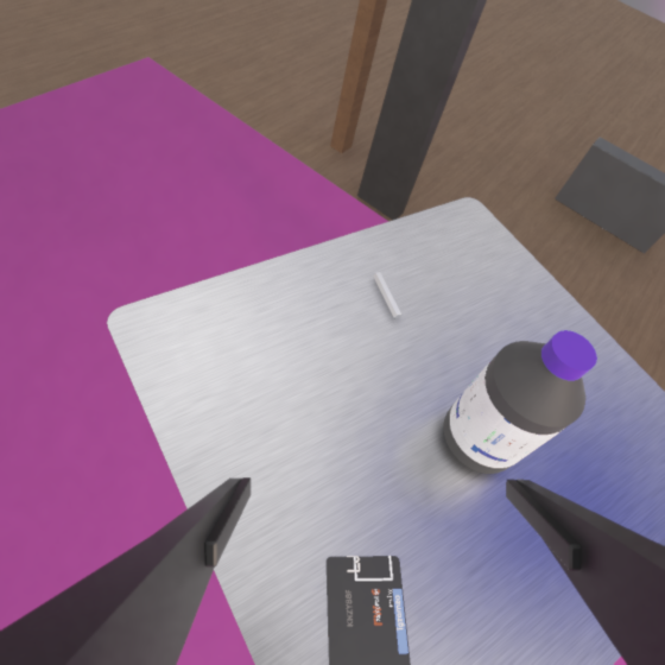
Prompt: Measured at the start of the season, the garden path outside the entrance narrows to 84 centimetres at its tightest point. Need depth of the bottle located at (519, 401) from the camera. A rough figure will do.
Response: 33 centimetres

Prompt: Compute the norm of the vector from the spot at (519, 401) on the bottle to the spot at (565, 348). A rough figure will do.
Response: 5 centimetres

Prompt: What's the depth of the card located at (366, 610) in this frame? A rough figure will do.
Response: 33 centimetres

